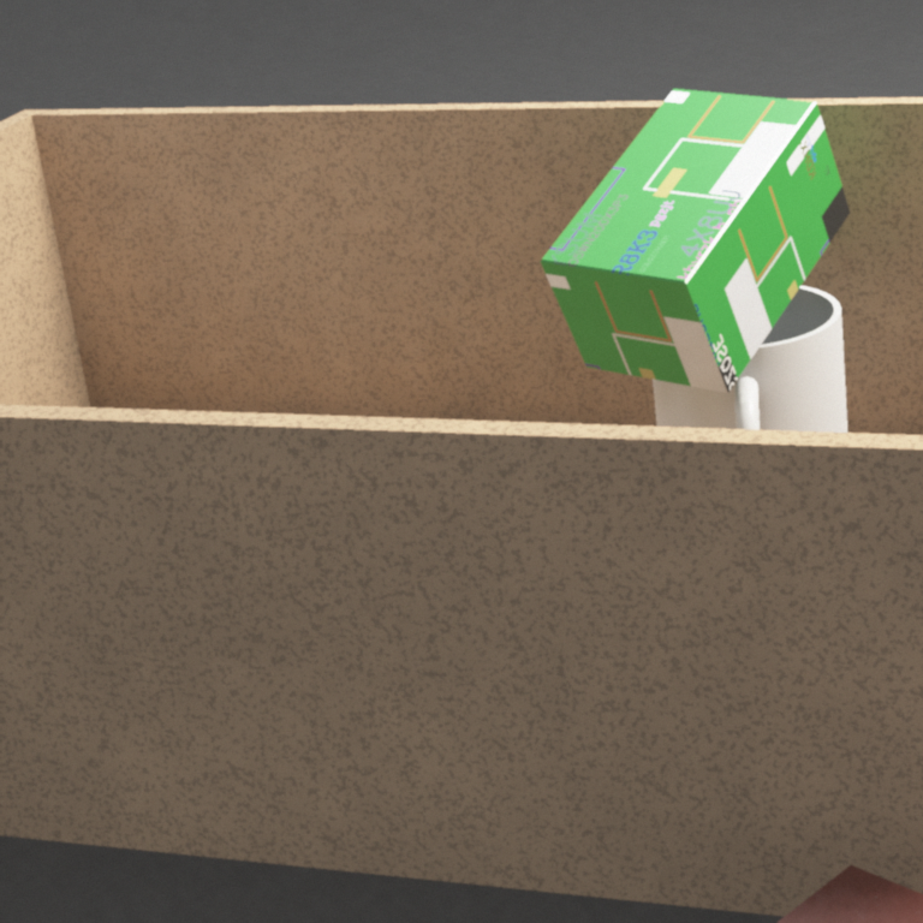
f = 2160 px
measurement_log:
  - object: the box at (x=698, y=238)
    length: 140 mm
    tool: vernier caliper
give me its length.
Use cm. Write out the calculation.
Real span ≈ 14.0 cm (your figure)
So the length is 14.0 cm.
